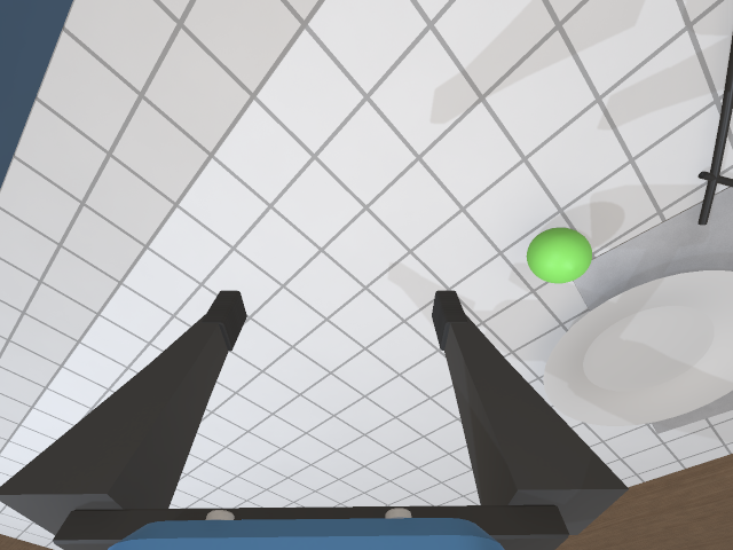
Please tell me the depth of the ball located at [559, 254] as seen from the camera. 20.6 cm.
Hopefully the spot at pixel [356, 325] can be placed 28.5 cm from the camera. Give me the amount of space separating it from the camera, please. 28.8 cm.
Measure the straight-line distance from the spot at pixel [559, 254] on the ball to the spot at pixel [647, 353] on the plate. 17.8 cm.
